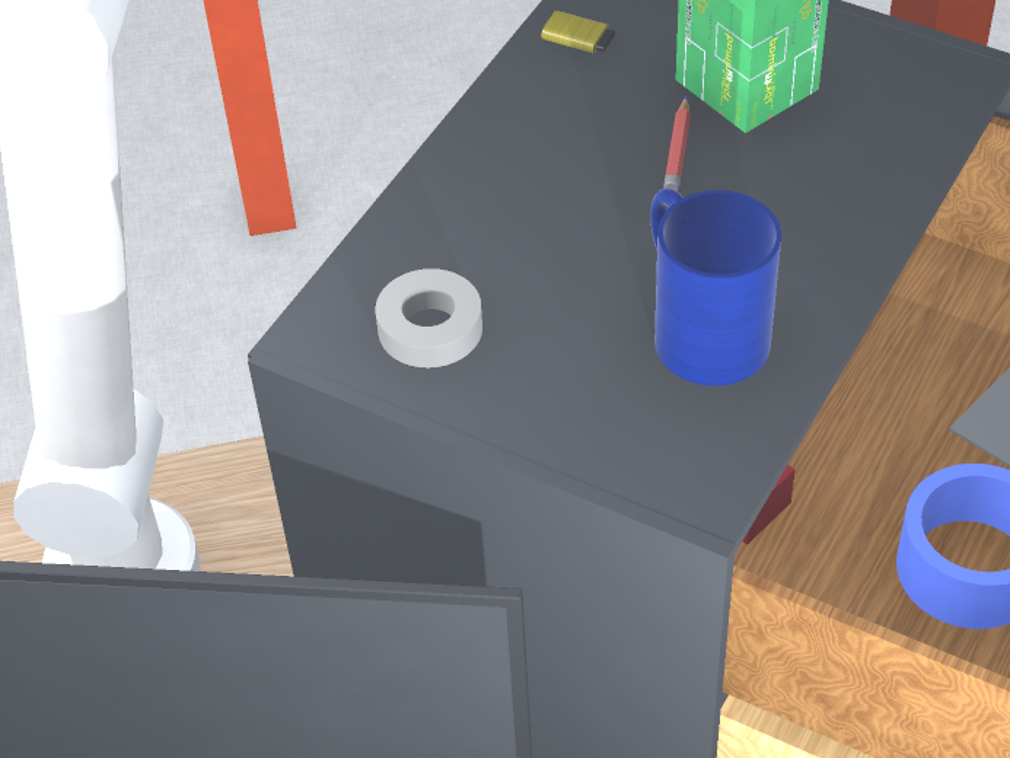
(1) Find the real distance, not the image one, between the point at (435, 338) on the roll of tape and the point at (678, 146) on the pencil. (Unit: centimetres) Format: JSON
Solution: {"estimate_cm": 23}
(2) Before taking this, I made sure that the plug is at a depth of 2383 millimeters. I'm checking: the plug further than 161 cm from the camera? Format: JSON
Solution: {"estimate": true}
